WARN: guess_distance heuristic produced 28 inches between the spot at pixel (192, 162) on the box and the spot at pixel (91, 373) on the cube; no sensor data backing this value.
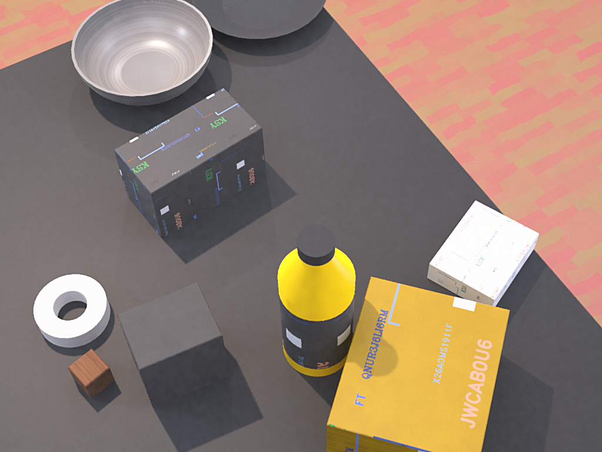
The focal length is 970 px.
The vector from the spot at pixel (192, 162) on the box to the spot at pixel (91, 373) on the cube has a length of 9 inches.
